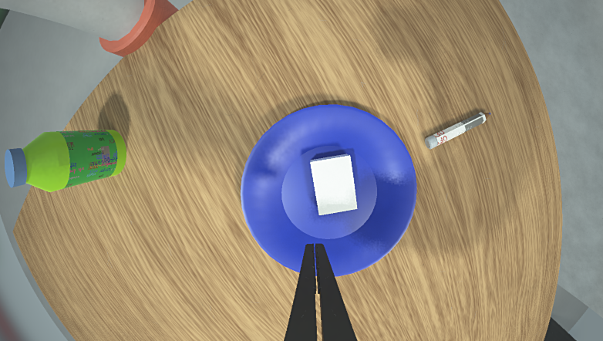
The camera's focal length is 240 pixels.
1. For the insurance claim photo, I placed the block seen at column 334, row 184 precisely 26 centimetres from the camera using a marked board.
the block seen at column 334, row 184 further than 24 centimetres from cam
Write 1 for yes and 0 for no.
1
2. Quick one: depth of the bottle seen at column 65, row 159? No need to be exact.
~18 centimetres
